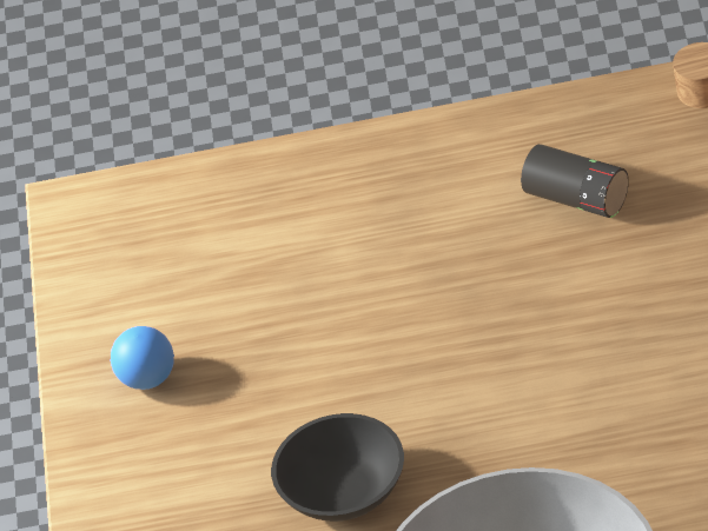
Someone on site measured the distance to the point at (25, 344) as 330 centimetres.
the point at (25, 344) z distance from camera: 330 centimetres.
